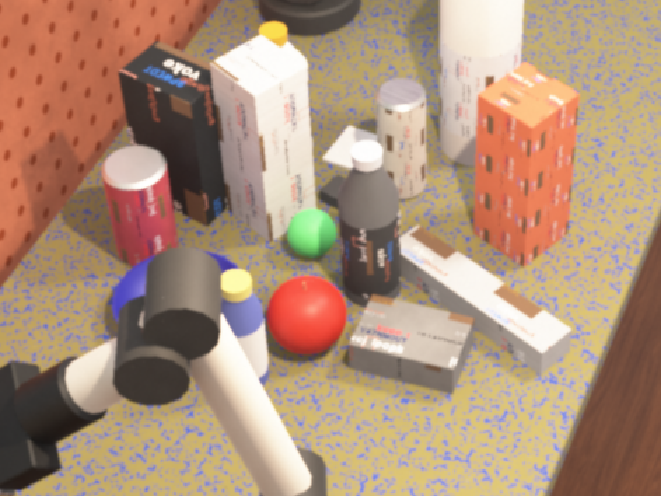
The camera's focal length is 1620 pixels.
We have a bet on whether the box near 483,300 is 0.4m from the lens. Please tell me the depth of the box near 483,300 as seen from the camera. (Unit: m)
It's about 1.6m away.
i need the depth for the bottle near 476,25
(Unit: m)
Depth: 1.7m.
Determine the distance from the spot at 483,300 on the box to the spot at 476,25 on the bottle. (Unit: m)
0.3m or so.
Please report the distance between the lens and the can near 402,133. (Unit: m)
That's 1.7m.
